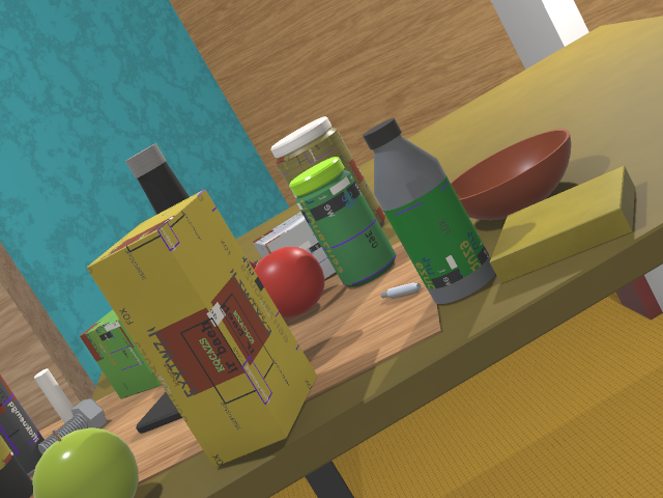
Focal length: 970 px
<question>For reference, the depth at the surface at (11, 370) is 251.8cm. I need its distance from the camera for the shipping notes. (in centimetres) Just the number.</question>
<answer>251.8</answer>
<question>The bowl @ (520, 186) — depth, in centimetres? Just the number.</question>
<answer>75.7</answer>
